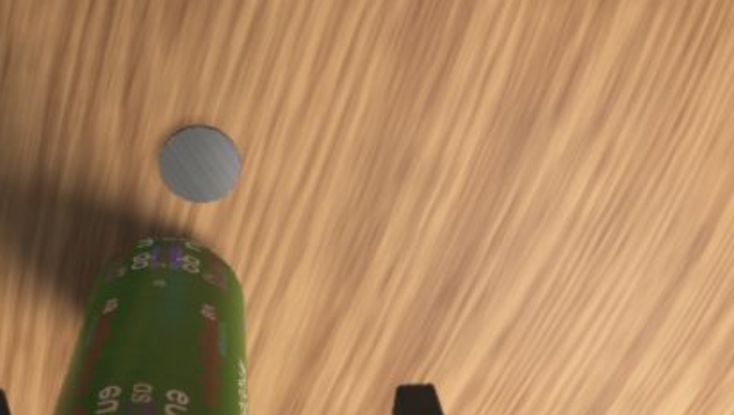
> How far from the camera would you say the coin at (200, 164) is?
209 mm.
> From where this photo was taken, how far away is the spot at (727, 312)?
279 mm.
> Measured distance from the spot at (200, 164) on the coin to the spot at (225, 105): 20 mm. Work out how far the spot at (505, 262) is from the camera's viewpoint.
242 mm.
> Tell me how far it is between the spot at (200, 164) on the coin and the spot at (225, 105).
20 mm.
